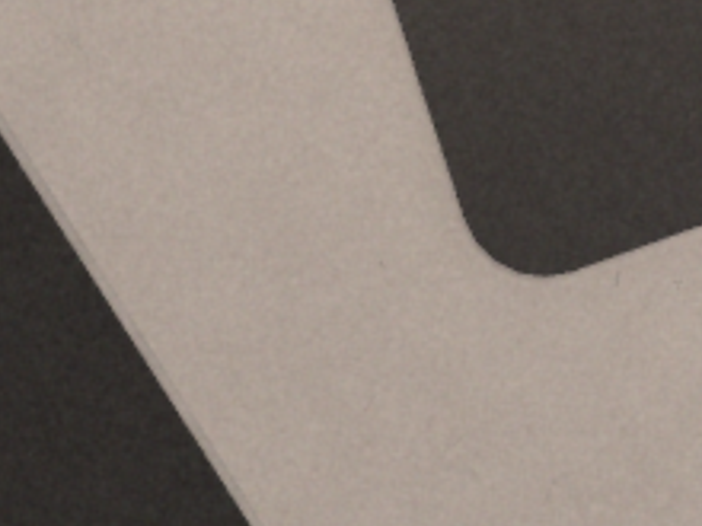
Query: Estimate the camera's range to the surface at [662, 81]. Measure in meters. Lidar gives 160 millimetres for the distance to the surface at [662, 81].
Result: That's 0.16 metres.
